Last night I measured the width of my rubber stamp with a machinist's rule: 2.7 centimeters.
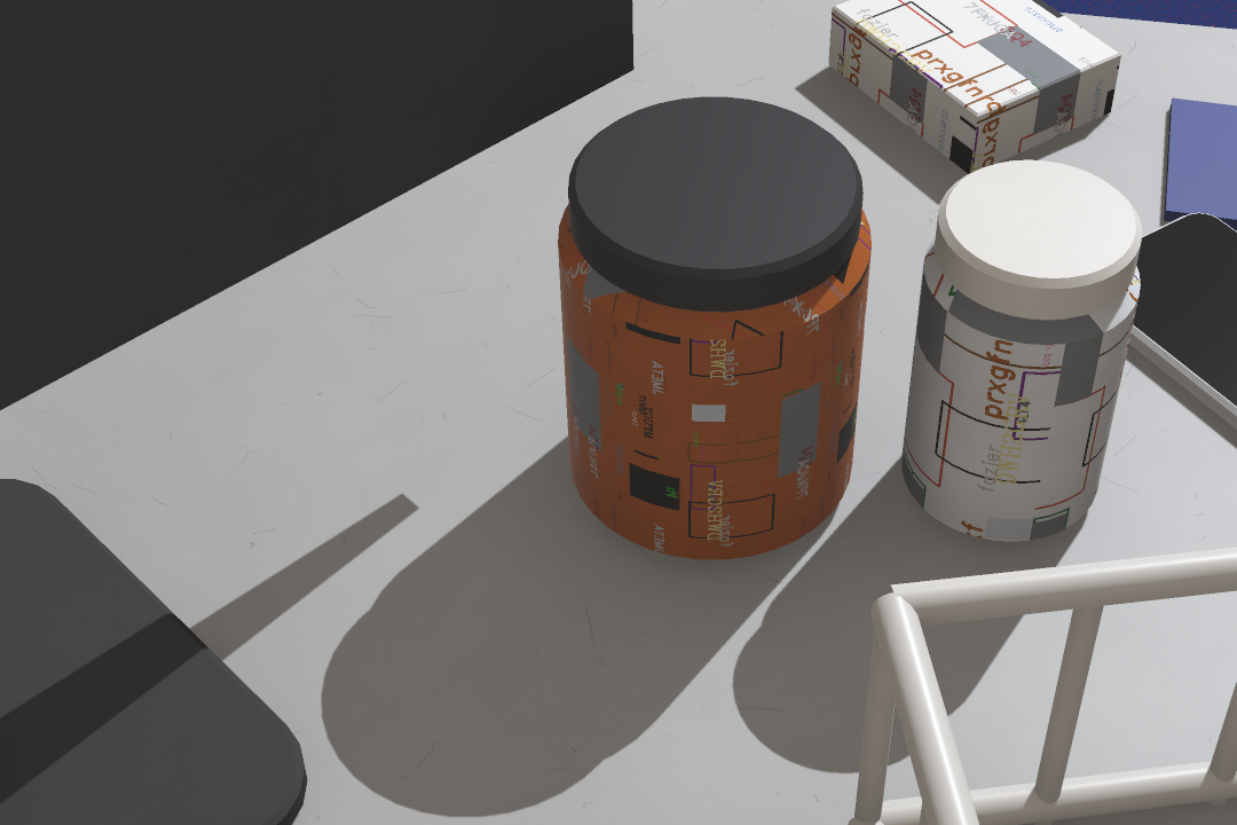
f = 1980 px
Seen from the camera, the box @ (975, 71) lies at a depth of 73.7 centimeters.
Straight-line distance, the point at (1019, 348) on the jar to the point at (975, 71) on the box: 22.2 centimeters.
